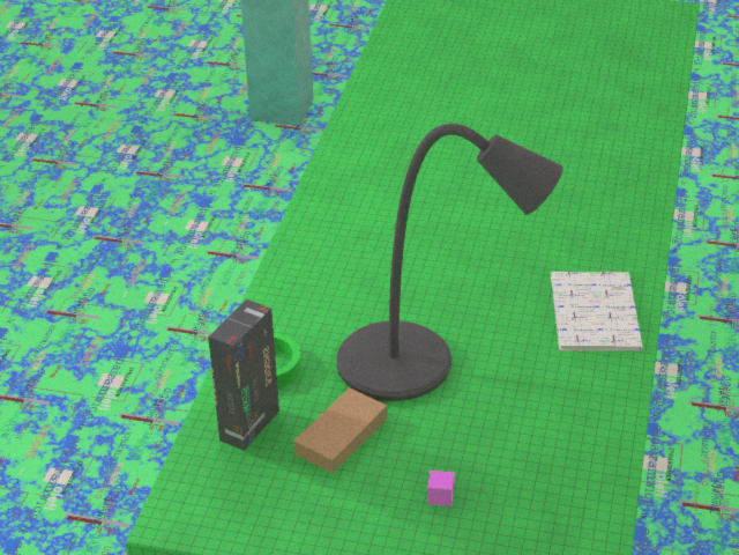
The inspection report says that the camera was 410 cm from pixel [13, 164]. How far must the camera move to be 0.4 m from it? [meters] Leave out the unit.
3.7
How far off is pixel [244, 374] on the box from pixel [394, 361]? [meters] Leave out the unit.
0.26
